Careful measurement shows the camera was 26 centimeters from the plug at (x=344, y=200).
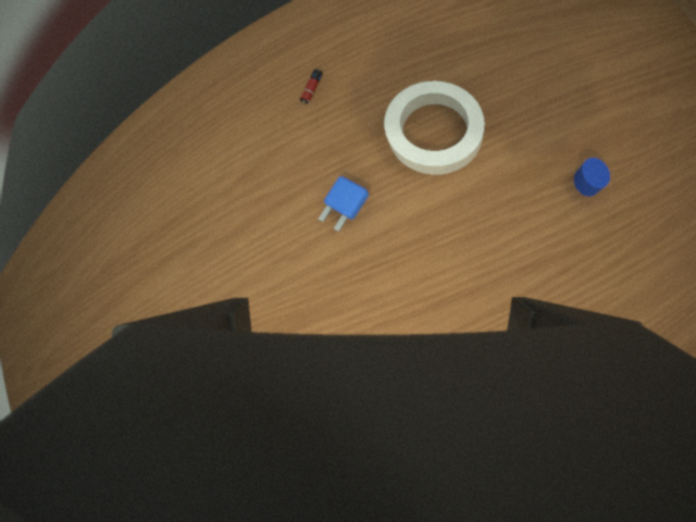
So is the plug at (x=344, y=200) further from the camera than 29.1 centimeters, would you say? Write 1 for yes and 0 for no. 0
